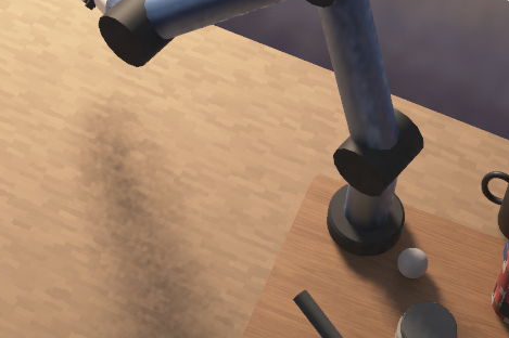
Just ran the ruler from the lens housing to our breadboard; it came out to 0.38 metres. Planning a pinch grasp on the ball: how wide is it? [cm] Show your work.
Distance from the camera ~ 201.2 cm
Endpoints: (397, 263), (428, 263)
Size in the image = 428 - 397 = 31 px
Focal length ~ 1440 px
Physical size = distance from the camera * size in the image / focal length = 201.2 * 31 / 1440 = 4.3 cm
